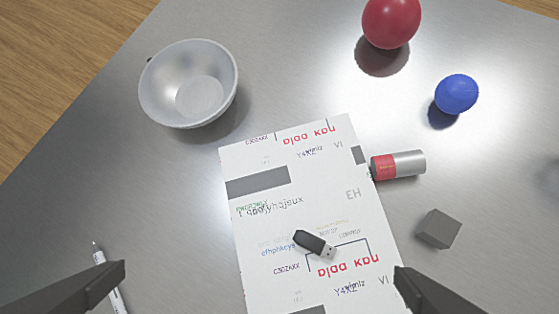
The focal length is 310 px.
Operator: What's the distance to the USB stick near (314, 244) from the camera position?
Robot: 292 mm
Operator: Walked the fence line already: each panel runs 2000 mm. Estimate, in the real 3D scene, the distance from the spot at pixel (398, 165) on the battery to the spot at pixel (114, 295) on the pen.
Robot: 315 mm
